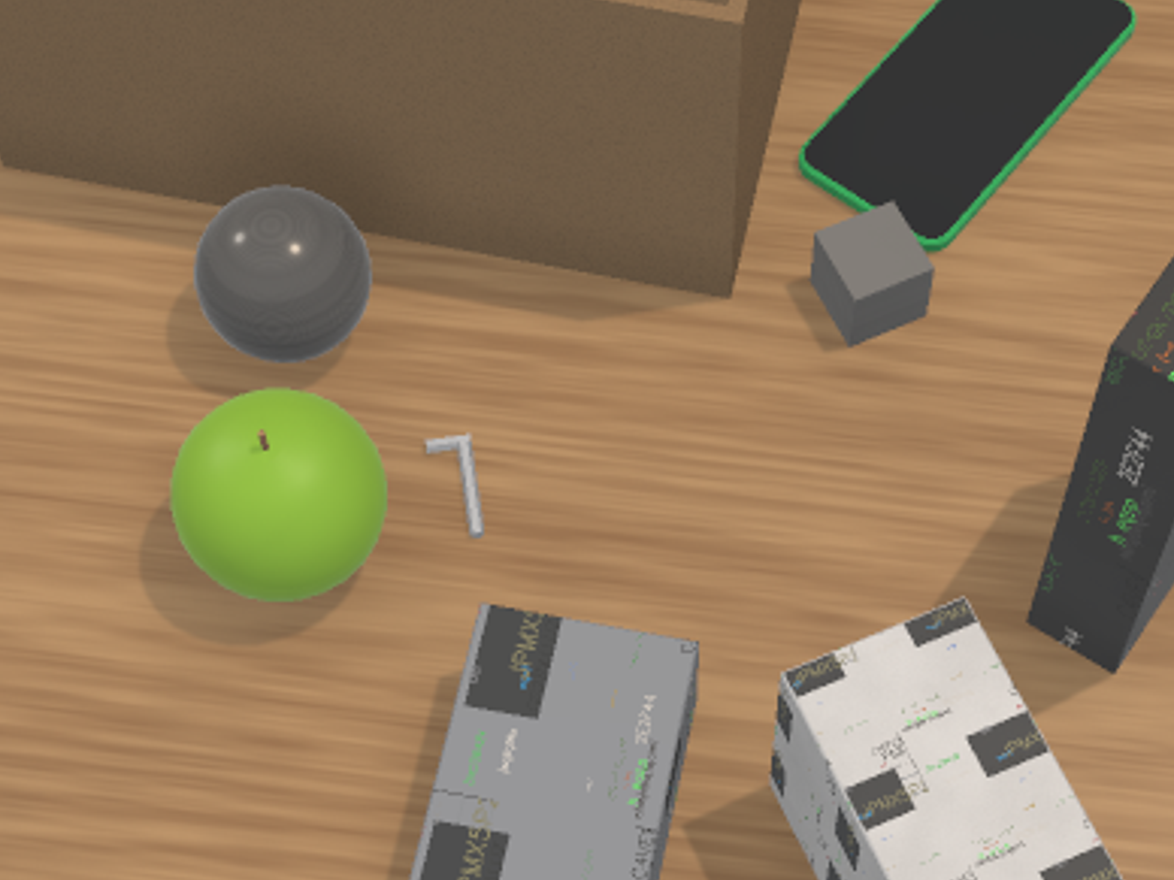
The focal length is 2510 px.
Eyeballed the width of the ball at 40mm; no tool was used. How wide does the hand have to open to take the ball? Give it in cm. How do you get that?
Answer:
Distance ≈ 93.3 cm
Edge pixels: (203, 235), (360, 314)
Apparent size = sqrt((360 - 203)^2 + (314 - 235)^2) = 176 px
Real size = distance * apparent size / focal length = 93.3 * 176 / 2510 = 6.5 cm
